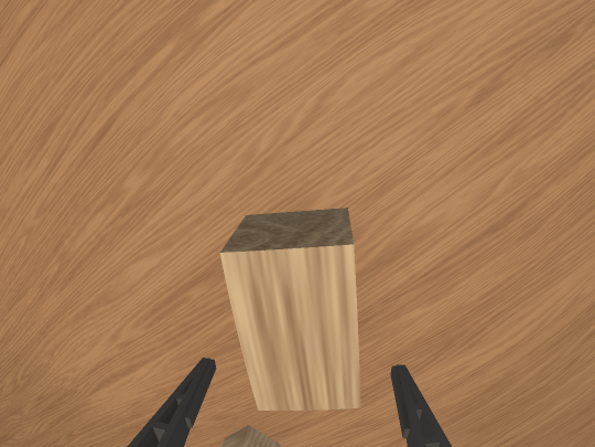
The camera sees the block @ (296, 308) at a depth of 172 mm.
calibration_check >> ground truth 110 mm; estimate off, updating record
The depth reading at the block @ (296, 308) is 110 mm.
